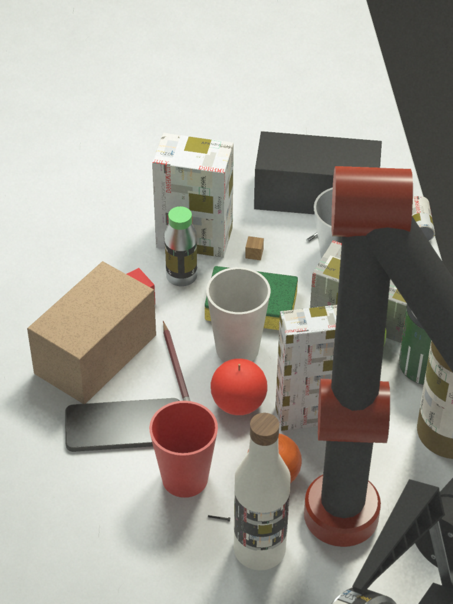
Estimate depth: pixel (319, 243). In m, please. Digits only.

1.88

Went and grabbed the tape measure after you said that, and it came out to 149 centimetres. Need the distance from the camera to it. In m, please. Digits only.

1.49

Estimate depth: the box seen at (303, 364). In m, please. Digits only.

1.28

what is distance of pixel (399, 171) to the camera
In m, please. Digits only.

1.04

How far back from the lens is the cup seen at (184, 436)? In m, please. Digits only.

1.3

